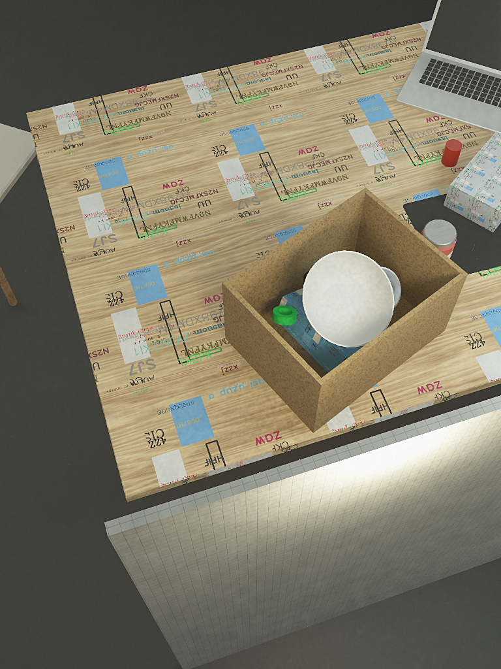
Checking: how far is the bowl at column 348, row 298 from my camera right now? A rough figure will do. Roughly 1.6 metres.
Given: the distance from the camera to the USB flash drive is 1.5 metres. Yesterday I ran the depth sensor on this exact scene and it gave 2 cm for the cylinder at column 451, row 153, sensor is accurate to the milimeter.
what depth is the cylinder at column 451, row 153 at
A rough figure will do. That 2 cm doesn't fit this picture. I'd estimate 2 metres.
